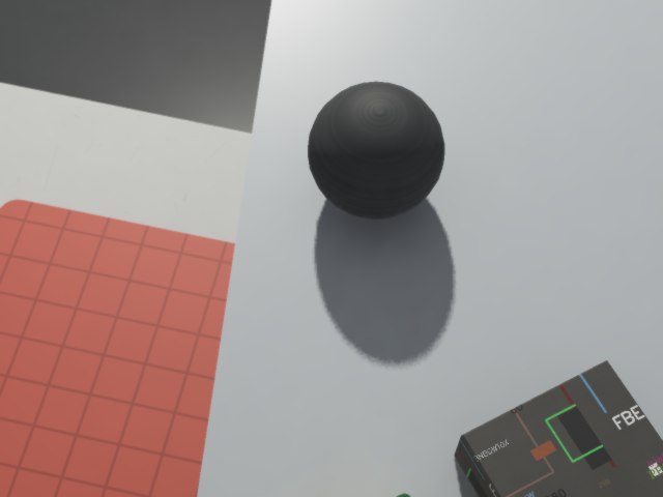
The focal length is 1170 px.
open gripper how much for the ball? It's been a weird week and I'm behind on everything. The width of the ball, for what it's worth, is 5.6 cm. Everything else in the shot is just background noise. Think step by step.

Physical span = 5.6 cm, as given
There's nothing to calculate: the width is 5.6 cm.
